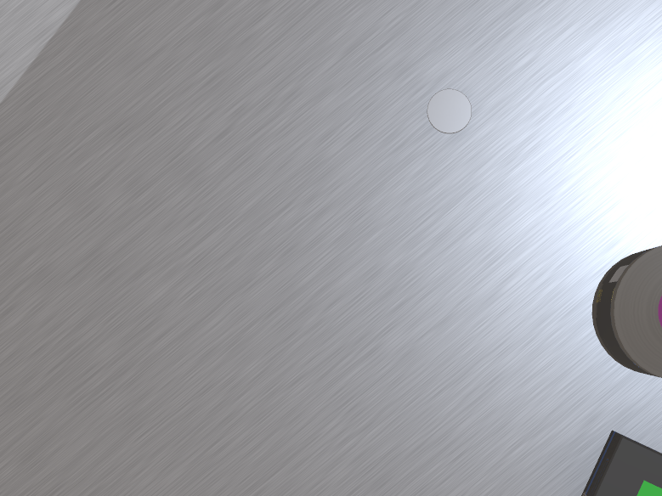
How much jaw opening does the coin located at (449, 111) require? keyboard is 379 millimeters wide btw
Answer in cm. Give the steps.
Distance from the camera ≈ 82.7 cm
Opposite edges: (427, 111), (471, 111)
Apparent span = 471 - 427 = 44 px
Focal length ≈ 1690 px
True span = distance from the camera × apparent span / focal length = 82.7 × 44 / 1690 = 2.2 cm
